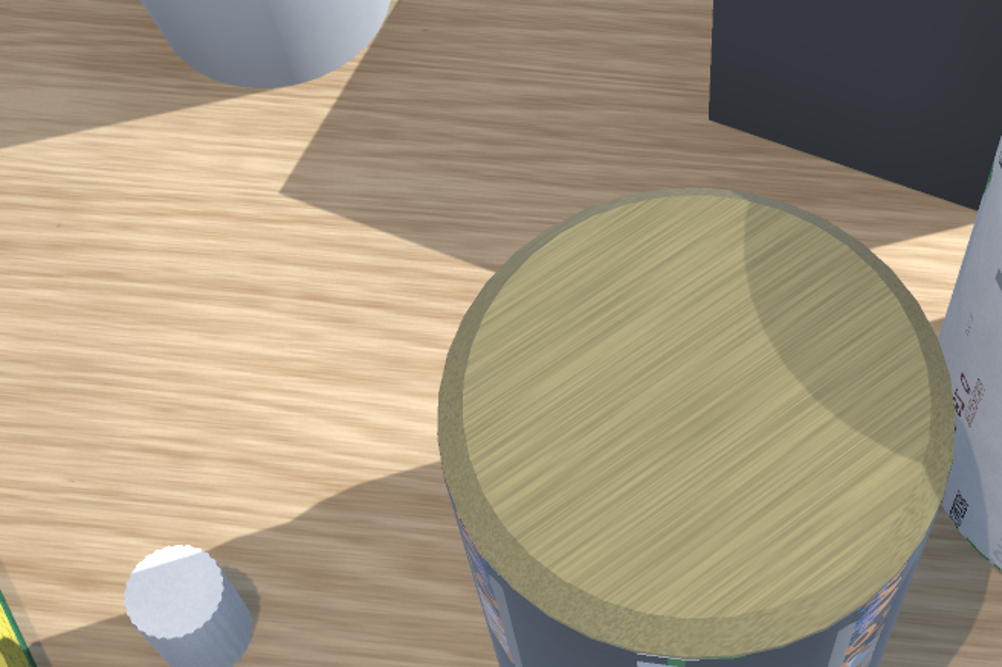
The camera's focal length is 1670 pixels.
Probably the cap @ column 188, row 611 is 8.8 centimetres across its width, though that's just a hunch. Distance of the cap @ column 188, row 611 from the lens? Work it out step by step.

Actual size ≈ 1.8 cm
Edges: (151, 645), (226, 578)
Size in the image = √((226 − 151)² + (645 − 578)²) = 101 px
Depth = focal length × actual size ÷ size in the image = 1670 × 1.8 ÷ 101 = 29.8 cm
